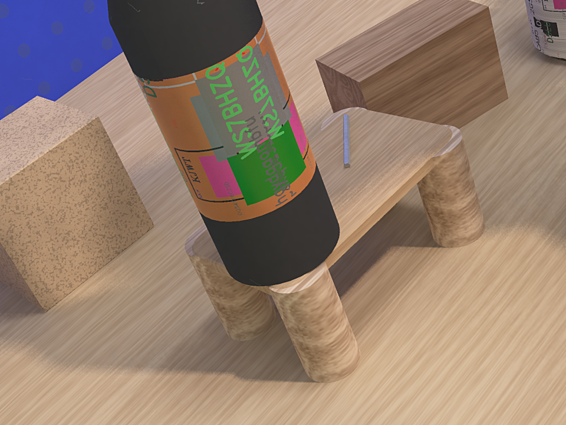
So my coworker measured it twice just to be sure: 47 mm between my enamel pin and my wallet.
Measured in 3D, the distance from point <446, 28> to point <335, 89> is 79 mm.
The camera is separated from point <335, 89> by 592 mm.
